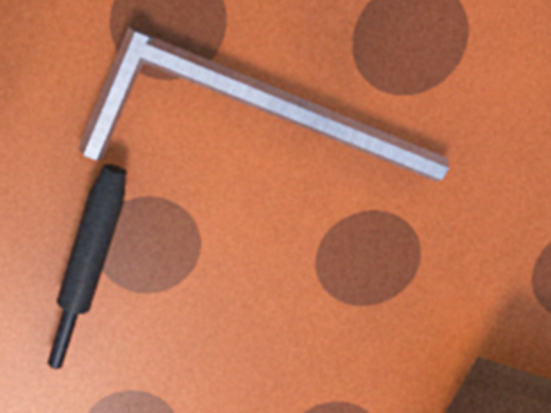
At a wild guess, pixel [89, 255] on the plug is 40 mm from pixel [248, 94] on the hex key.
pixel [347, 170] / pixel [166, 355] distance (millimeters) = 65
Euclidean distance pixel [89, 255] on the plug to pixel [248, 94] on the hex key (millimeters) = 52
